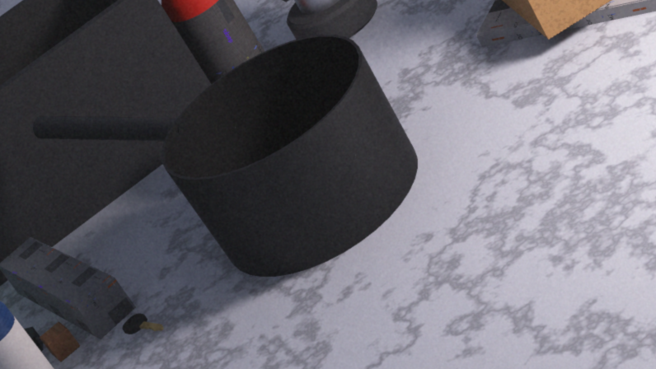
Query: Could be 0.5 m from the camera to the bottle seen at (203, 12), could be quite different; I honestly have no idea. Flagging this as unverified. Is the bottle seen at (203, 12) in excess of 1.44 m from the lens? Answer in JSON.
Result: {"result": true}
